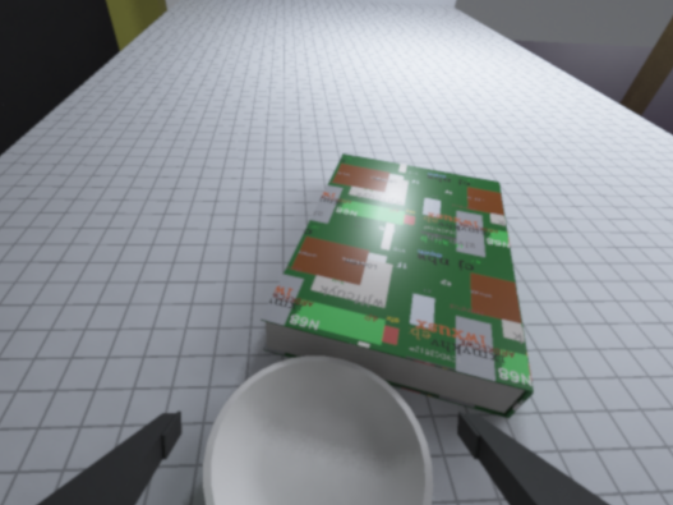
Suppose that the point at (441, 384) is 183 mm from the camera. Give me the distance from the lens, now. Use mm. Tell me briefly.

The depth is 183 mm.

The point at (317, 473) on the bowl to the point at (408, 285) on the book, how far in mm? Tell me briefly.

I get 106 mm.

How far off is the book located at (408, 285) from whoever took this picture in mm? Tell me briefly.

209 mm from the camera.

